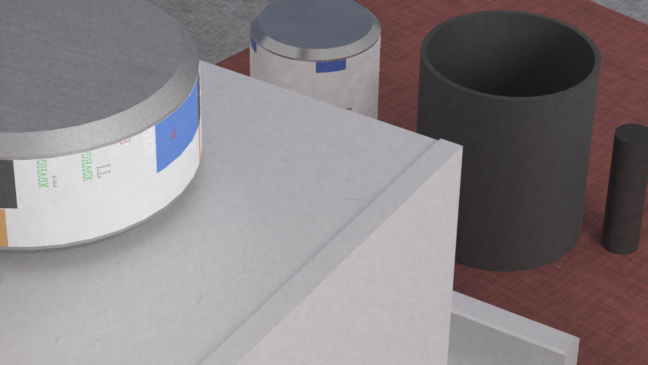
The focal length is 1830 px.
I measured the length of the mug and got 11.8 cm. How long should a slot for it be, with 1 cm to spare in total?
12.8 cm
